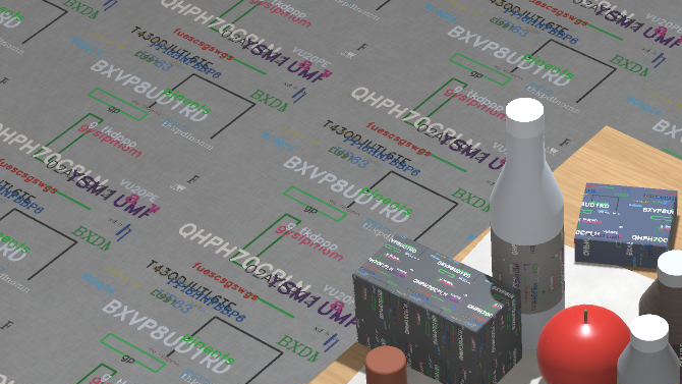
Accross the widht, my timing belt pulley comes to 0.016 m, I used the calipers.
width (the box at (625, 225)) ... 0.08 m
